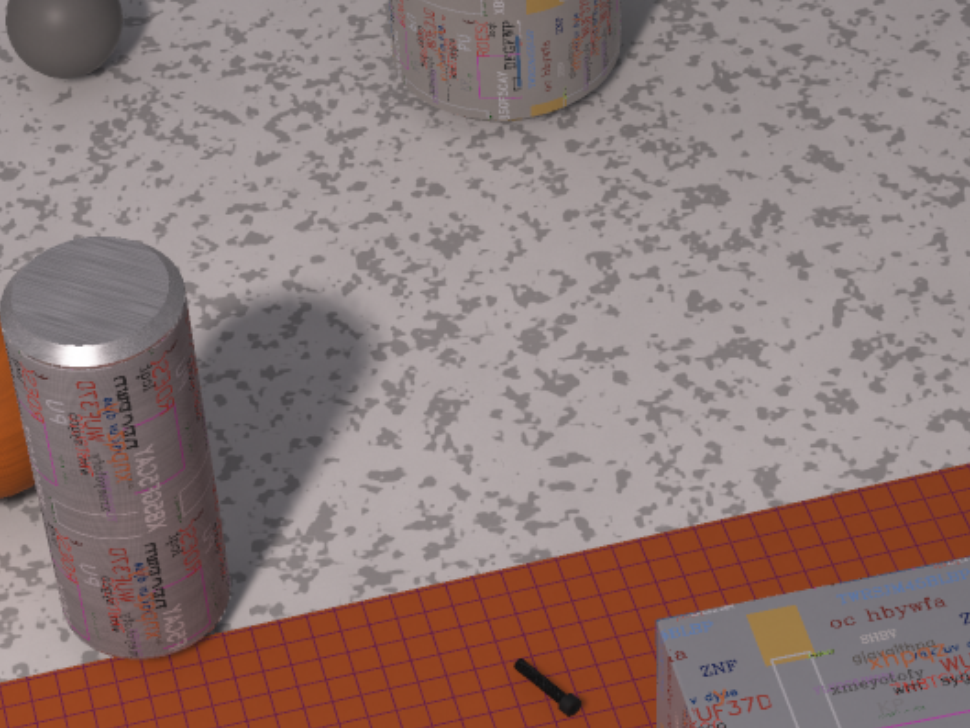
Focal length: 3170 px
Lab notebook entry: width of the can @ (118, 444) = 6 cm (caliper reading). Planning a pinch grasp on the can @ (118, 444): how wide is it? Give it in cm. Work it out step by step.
True size = 6.0 cm (from the question)
So the width is 6.0 cm.
